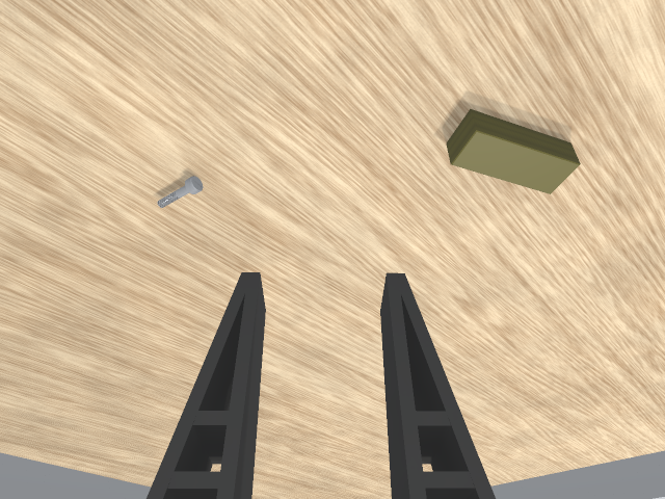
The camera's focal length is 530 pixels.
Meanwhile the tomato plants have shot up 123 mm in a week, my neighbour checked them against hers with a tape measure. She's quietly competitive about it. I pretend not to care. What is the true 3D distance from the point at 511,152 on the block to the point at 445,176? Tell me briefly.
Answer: About 36 mm apart.
